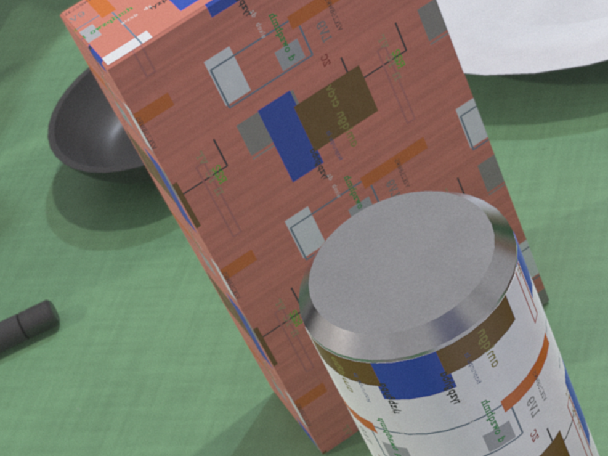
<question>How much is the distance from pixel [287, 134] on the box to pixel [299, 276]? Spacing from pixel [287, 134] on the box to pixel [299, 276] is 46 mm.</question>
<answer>46 mm</answer>
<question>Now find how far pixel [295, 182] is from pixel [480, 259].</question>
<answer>102 mm</answer>
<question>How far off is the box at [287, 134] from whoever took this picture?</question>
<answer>423 mm</answer>
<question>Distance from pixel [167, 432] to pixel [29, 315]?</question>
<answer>82 mm</answer>
